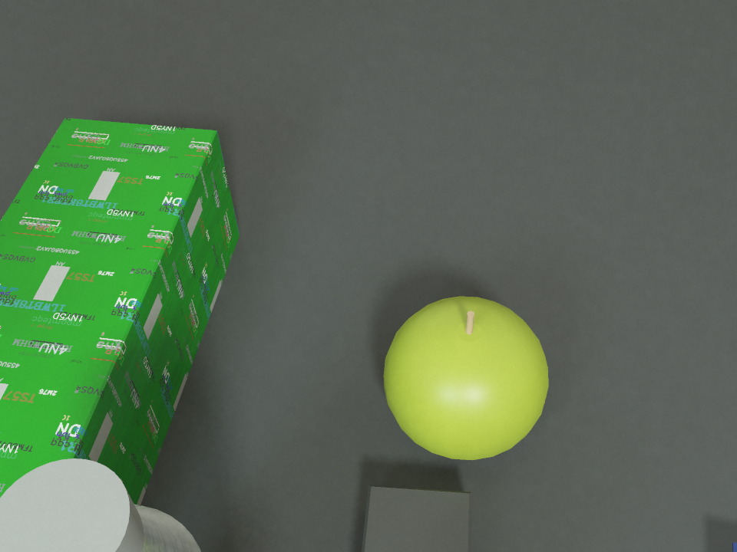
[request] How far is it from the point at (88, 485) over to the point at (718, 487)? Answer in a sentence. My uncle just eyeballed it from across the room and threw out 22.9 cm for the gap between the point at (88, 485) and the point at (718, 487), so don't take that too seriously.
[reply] The distance is about 23.8 cm.
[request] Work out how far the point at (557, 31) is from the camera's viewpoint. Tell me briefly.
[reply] About 52.3 cm.
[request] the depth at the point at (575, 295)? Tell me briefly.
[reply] 38.6 cm from the camera.
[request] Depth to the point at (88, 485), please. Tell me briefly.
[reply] Maybe 18.5 cm.
